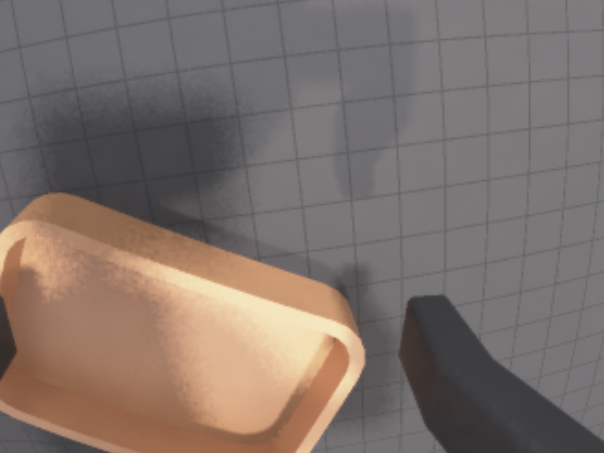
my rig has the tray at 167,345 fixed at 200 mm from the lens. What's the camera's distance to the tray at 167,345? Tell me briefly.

That's given as 200 mm.

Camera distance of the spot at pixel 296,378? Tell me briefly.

Depth: 212 mm.

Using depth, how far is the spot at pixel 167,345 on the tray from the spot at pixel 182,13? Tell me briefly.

123 mm

